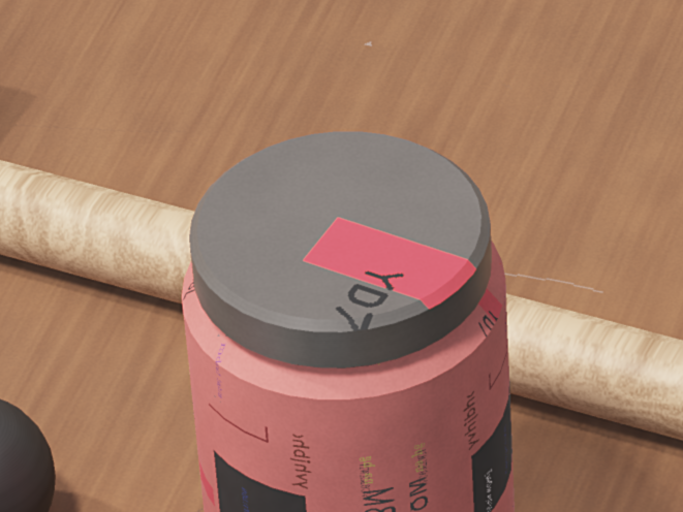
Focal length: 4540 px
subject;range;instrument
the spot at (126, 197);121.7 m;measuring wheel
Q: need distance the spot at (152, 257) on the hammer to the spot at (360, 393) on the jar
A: 19.1 cm.
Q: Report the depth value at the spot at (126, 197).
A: I think there's been a mix-up: it looks like 121.7 cm, not 121.7 m.
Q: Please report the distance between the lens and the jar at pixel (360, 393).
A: 102.4 cm.
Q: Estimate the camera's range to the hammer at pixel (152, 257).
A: 120.5 cm.
